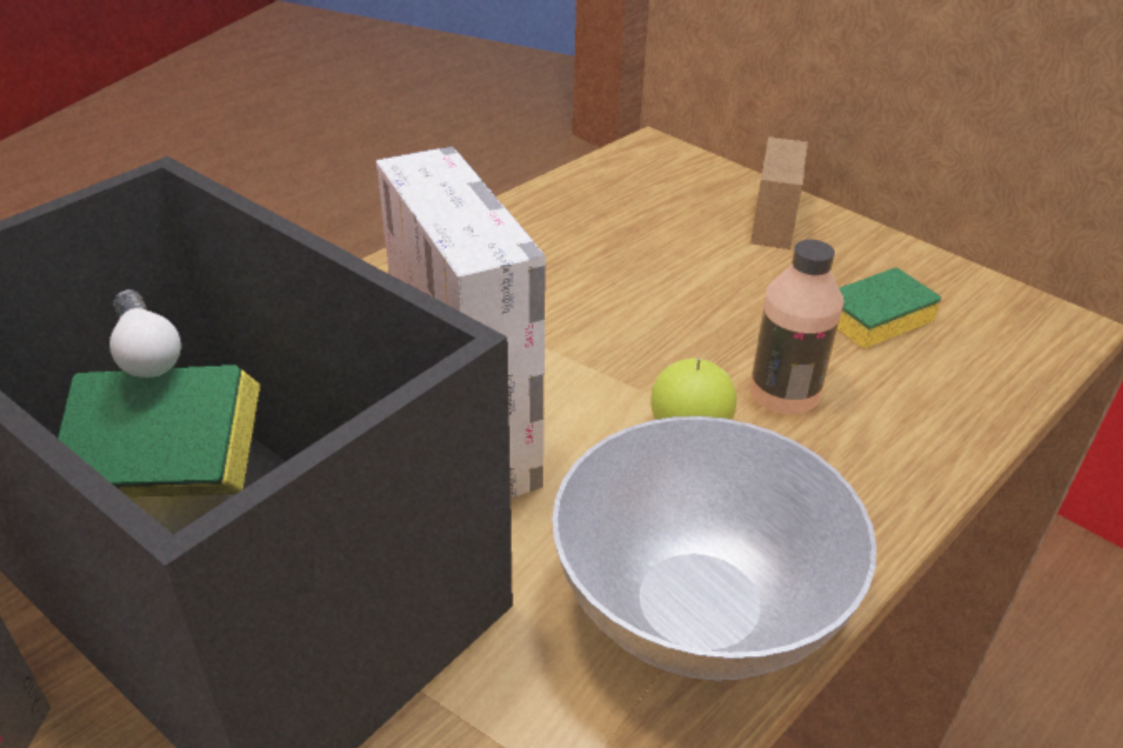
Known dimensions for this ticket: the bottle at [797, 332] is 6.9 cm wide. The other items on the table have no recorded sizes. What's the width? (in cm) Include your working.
Real size ~ 6.9 cm (from the question)
Answer: 6.9 cm
